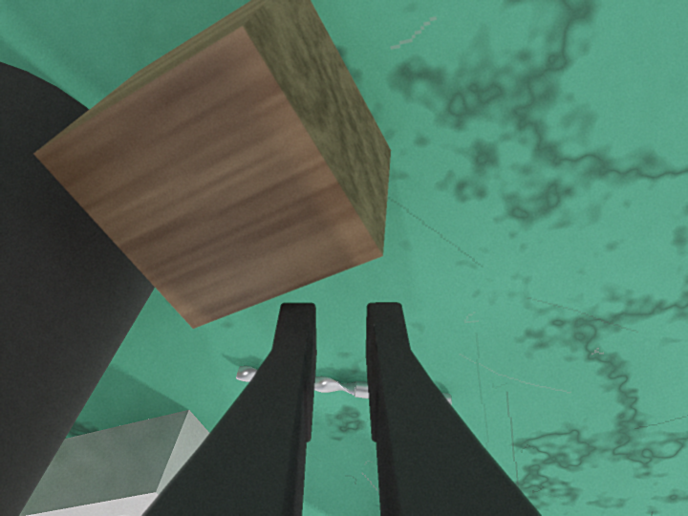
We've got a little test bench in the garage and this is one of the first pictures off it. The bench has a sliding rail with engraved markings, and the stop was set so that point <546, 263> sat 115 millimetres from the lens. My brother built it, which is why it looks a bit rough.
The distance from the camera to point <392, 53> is 93 millimetres.
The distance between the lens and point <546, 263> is 115 millimetres.
